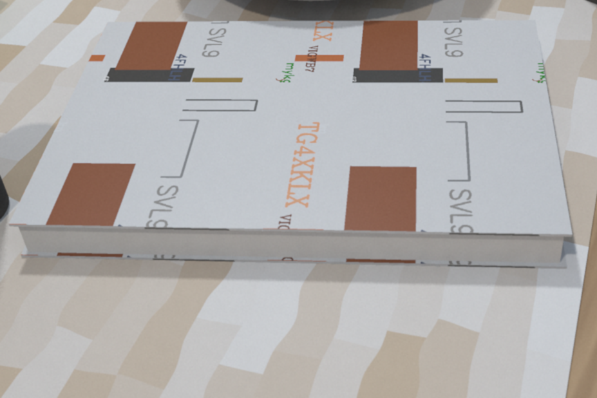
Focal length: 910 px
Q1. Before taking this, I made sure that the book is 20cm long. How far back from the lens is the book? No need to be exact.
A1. 35cm.

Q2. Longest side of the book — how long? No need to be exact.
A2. 20cm.

